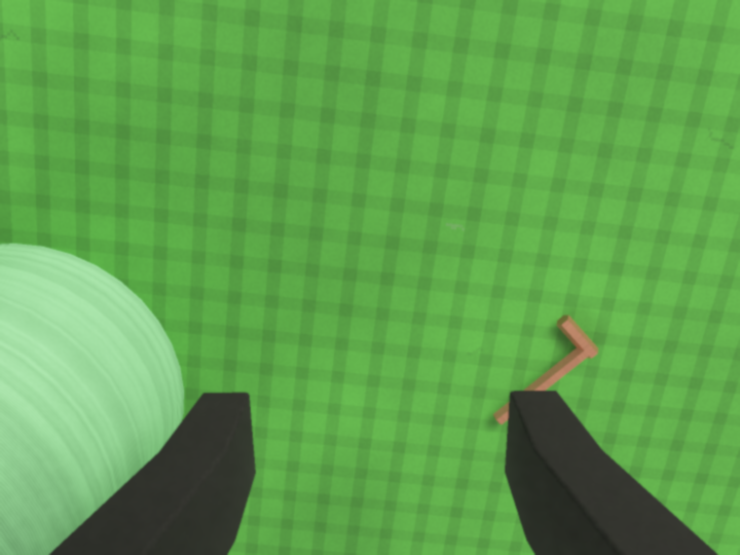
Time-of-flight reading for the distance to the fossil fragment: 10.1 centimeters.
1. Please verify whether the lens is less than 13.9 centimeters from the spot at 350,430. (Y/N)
N
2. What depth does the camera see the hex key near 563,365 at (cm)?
roughly 17.5 centimeters
